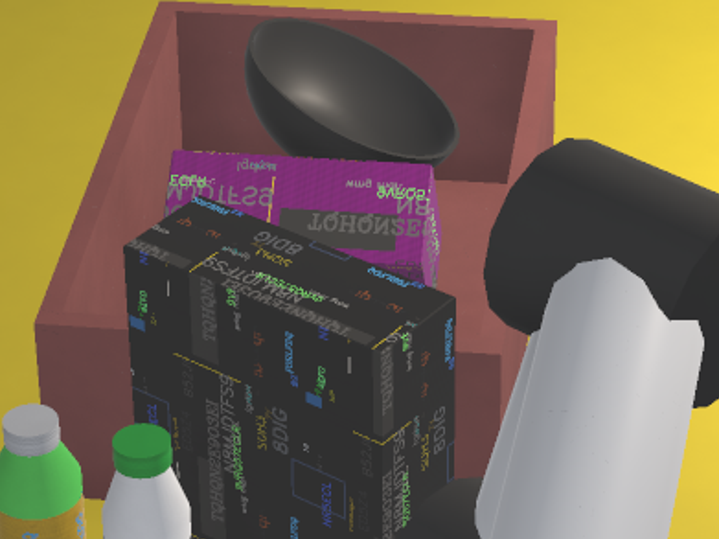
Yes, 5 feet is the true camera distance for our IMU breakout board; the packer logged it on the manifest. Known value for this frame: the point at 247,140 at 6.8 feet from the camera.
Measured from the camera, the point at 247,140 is 6.8 feet away.
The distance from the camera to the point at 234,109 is 6.8 feet.
